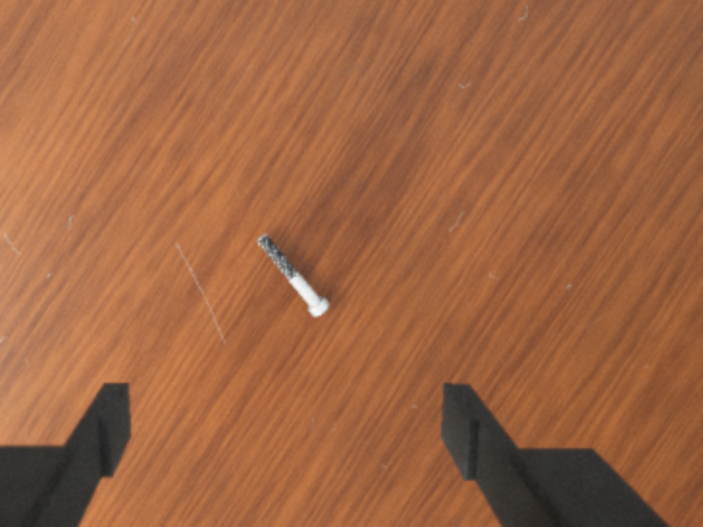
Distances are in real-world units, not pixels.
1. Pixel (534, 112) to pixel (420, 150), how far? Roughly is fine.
0.06 metres
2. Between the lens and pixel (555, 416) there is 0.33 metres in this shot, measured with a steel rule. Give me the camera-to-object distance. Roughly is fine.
0.33 metres
